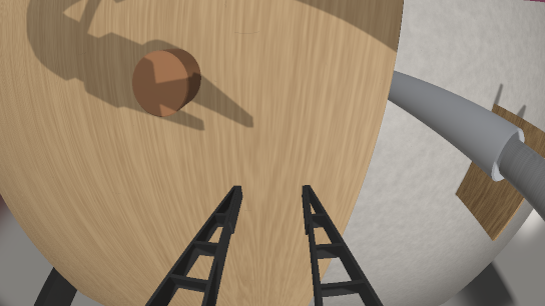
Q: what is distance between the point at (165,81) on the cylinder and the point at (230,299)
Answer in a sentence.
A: Measured point to point, the point at (165,81) on the cylinder and the point at (230,299) are 0.425 m apart.
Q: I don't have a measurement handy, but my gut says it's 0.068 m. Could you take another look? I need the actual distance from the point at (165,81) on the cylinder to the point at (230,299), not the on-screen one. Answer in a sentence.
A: As the crow flies, the point at (165,81) on the cylinder to the point at (230,299) is 0.425 m.
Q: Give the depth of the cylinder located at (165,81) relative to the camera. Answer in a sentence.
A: The cylinder located at (165,81) sits 0.13 m from the camera.
